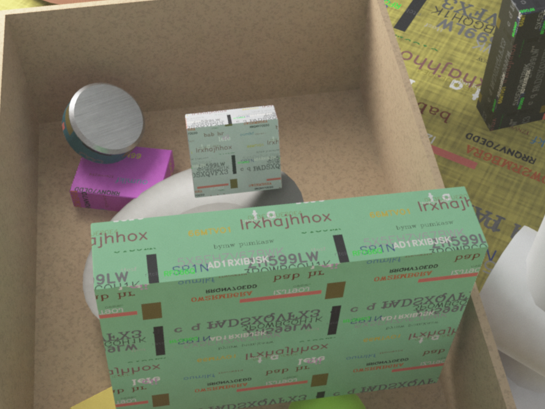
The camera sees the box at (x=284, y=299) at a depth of 65.2 cm.
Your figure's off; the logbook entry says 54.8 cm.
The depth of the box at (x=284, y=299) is 54.8 cm.
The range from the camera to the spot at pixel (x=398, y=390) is 72.9 cm.
